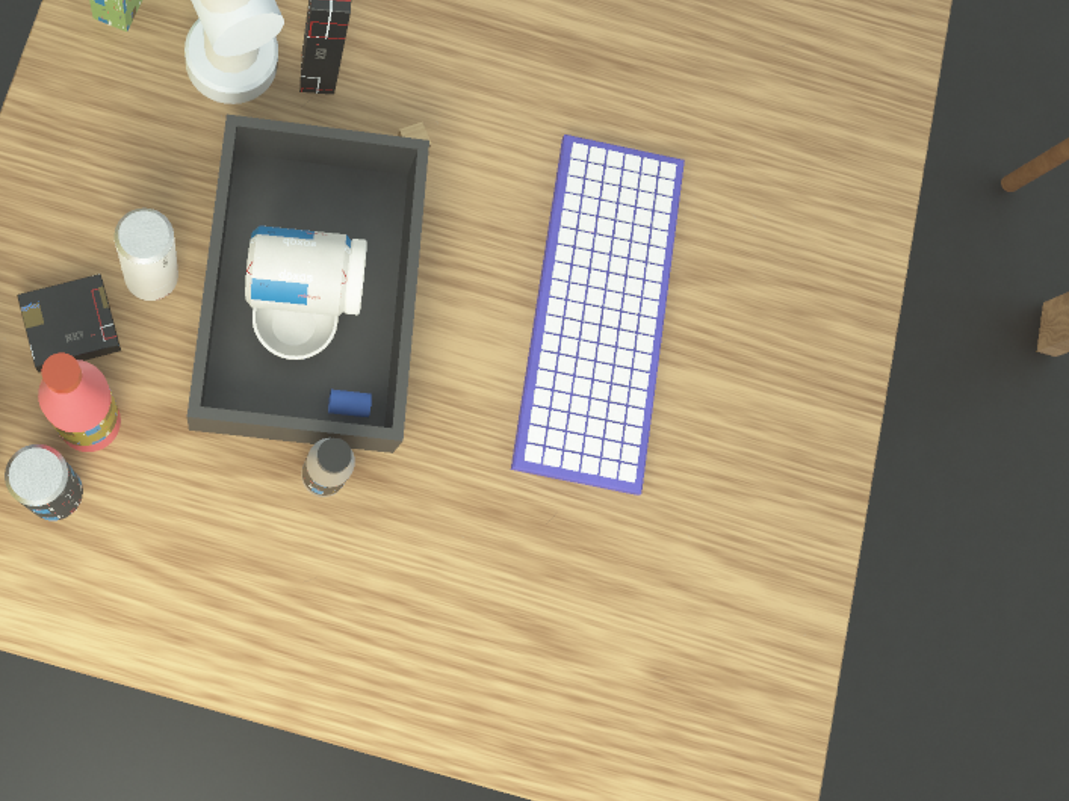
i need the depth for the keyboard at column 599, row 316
Roughly 132.2 cm.
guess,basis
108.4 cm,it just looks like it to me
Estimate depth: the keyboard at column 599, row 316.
Roughly 132.2 cm.
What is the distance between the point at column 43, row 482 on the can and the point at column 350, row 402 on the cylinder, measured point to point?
Roughly 30.7 cm.
